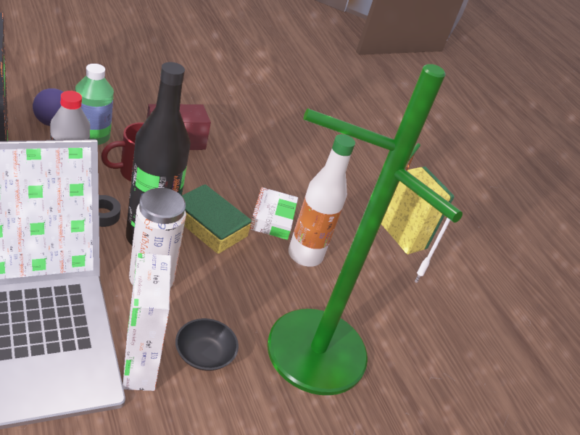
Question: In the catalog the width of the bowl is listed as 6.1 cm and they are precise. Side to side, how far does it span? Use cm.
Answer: 6.1 centimeters.

